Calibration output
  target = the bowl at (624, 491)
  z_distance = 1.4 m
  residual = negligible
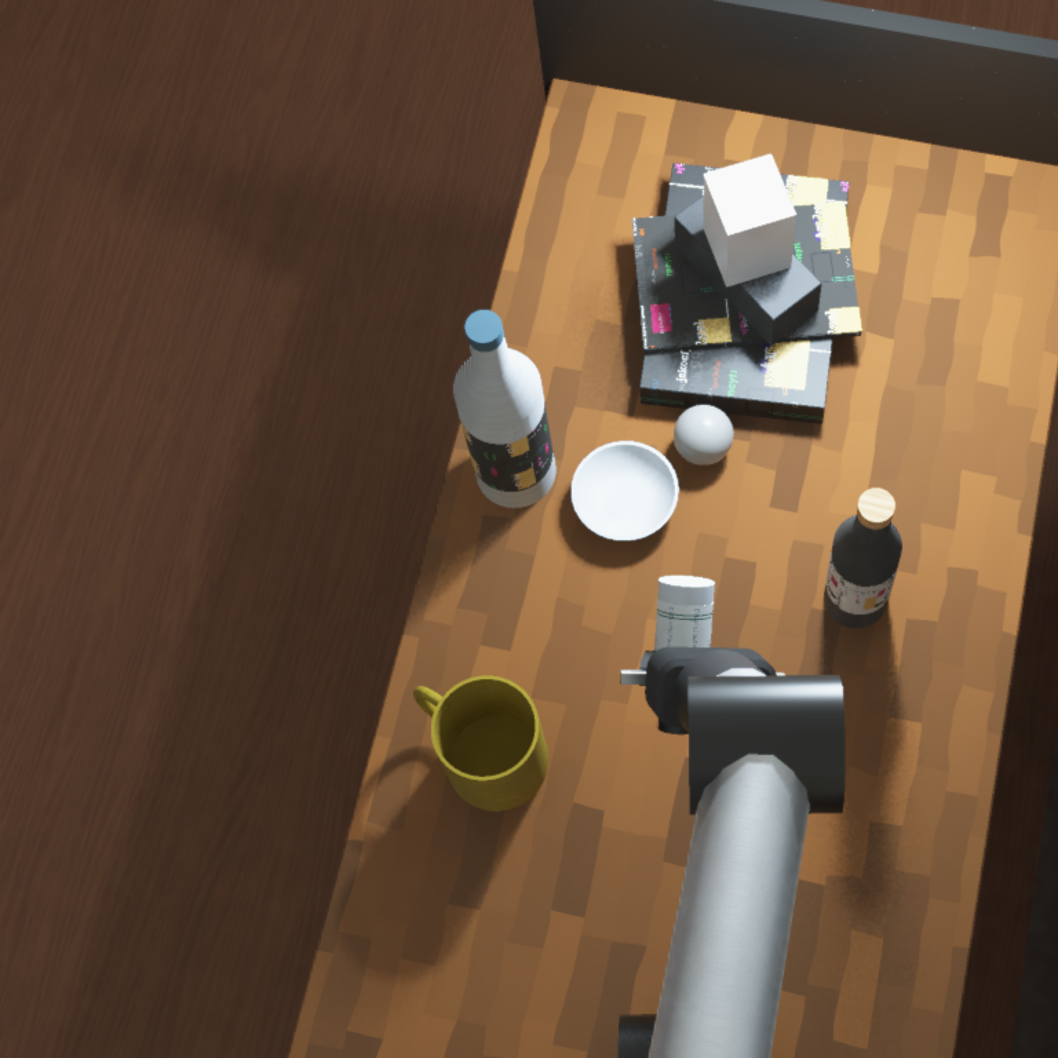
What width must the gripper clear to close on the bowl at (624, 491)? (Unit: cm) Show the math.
Distance = 140.0 cm (as stated)
Edges: (572, 490), (677, 490)
Size in pixels = 677 - 572 = 105 px
Focal length ~ 1960 px
Physical size = distance * size in pixels / focal length = 140.0 * 105 / 1960 = 7.5 cm
